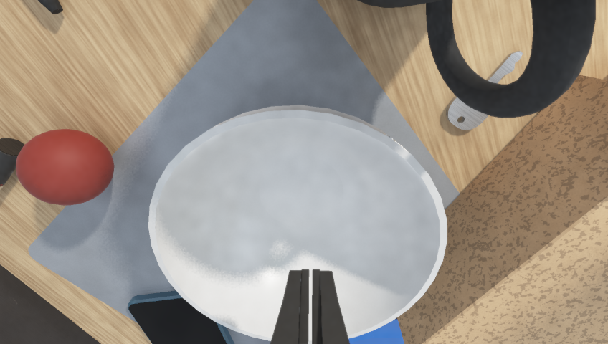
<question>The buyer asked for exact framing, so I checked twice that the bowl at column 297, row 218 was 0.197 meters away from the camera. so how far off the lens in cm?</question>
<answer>The bowl at column 297, row 218 sits 19.7 centimetres from the camera.</answer>
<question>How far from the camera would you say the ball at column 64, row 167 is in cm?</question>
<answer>The range from the camera to the ball at column 64, row 167 is 14.7 centimetres.</answer>
